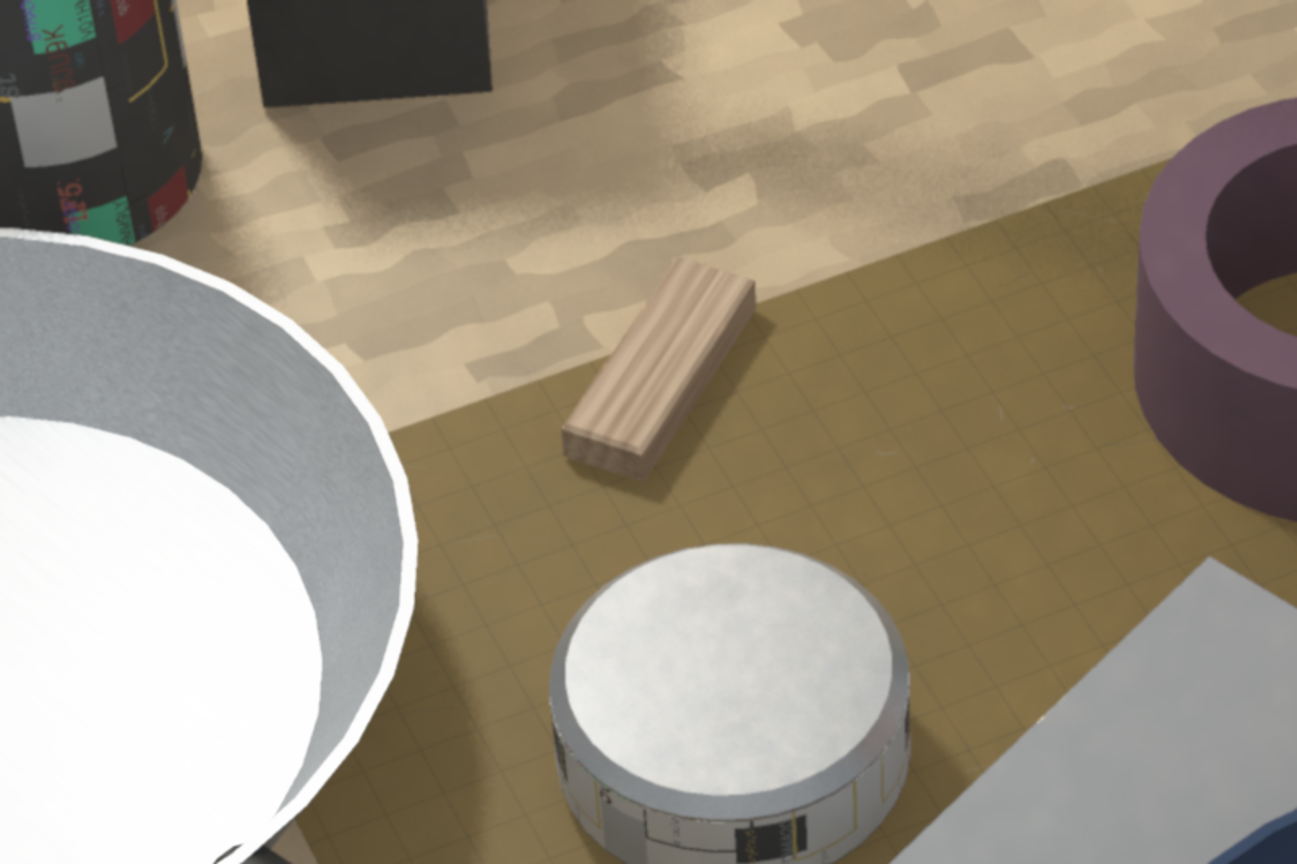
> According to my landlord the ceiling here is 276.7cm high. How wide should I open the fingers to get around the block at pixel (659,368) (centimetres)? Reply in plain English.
The width of the block at pixel (659,368) is 2.6cm.
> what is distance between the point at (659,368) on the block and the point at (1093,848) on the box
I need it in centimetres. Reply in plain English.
Going straight from the point at (659,368) on the block to the point at (1093,848) on the box covers 19.6cm.
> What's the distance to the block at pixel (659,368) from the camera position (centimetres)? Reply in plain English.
The z-distance from the camera to the block at pixel (659,368) is 114.3cm.
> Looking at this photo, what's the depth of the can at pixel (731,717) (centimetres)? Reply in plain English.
Along the camera's viewing axis, the can at pixel (731,717) is 103.9cm out.
